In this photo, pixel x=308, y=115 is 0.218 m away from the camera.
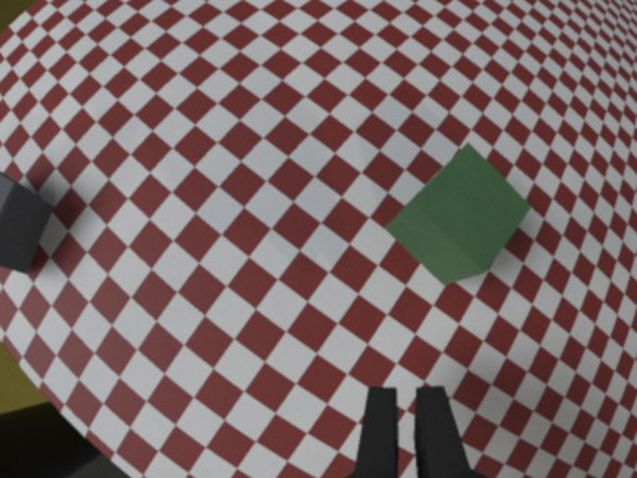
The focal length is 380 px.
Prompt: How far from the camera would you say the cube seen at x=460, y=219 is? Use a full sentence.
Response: The depth of the cube seen at x=460, y=219 is 0.161 m.

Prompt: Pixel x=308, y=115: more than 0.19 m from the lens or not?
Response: Yes

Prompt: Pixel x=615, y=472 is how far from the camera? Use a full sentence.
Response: Pixel x=615, y=472 sits 0.179 m from the camera.

